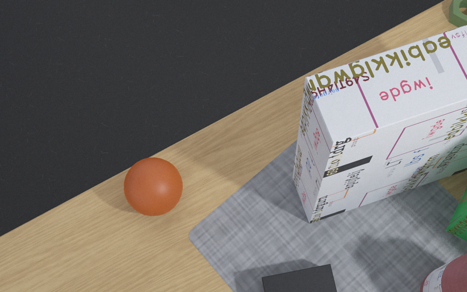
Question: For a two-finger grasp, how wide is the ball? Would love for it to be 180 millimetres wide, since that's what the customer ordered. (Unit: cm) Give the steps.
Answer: Distance ≈ 67.1 cm
Endpoints: (123, 186), (182, 186)
Span in the image = 182 - 123 = 59 px
Focal length ≈ 600 px
Physical span = distance · span in the image / focal length = 67.1 · 59 / 600 = 6.6 cm
